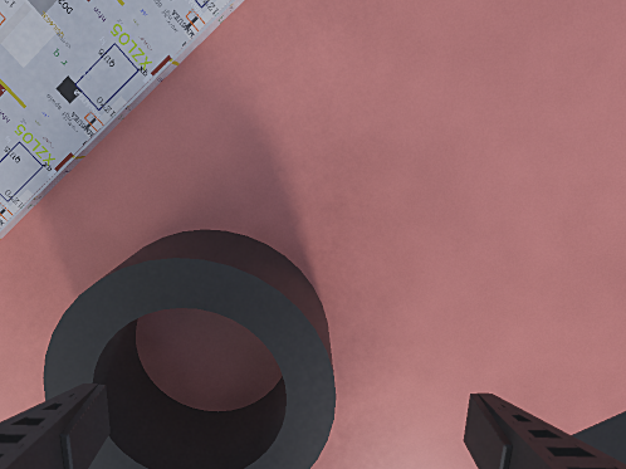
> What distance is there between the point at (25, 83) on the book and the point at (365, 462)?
9.3 inches
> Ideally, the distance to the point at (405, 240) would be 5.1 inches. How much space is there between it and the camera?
8.4 inches
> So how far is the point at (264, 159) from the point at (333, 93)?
1.6 inches
